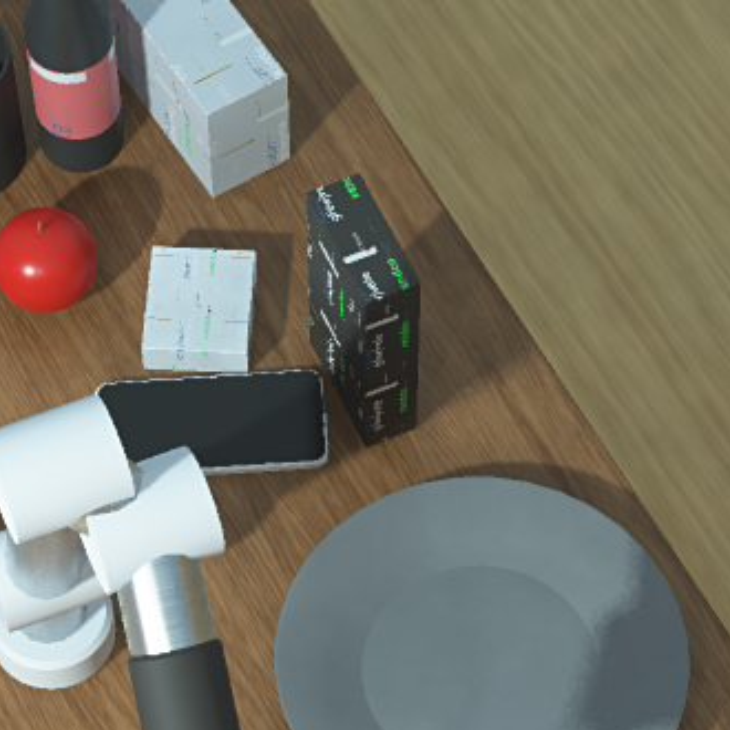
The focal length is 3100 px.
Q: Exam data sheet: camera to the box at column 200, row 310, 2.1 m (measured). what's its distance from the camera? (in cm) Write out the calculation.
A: Distance from the camera = 210.0 cm (your figure)
No estimate is needed, so the answer is 210.0 cm.
